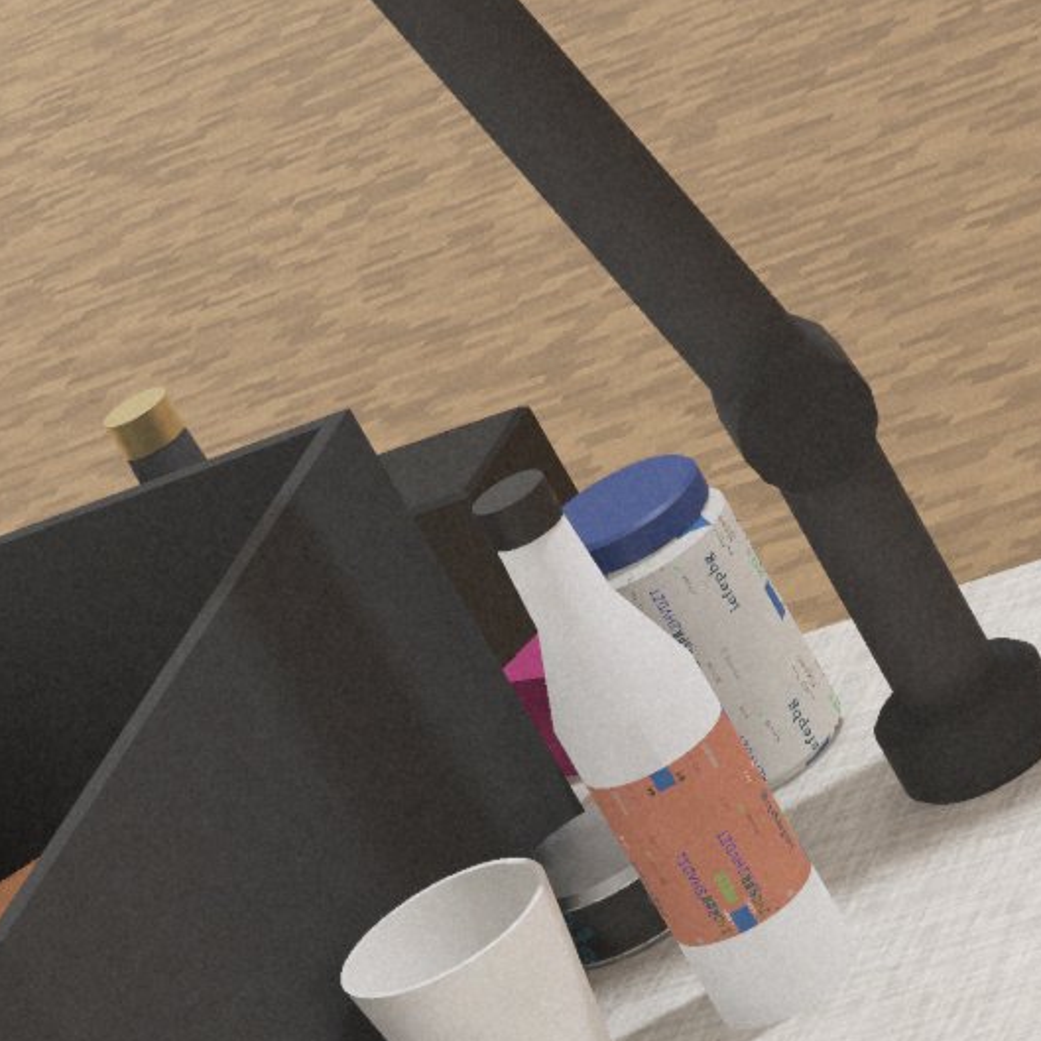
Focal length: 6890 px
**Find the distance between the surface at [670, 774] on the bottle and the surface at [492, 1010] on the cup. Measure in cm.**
11 centimeters.

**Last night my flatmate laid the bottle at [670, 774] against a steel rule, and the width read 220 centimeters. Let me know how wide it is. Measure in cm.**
About 6 centimeters, going by the photo. Is 220 centimeters a typo?

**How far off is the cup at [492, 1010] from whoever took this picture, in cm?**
260 centimeters.

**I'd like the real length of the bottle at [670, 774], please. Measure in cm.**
24 centimeters.

